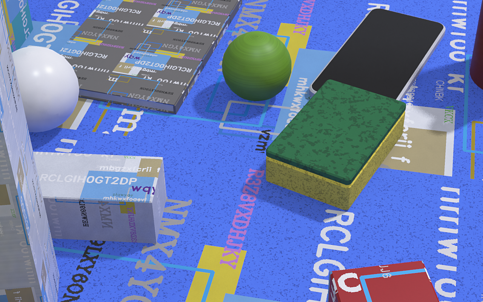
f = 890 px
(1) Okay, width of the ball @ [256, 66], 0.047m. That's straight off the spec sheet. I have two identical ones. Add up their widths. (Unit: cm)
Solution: 9.4 centimetres
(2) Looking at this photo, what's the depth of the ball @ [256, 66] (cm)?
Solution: 59 centimetres
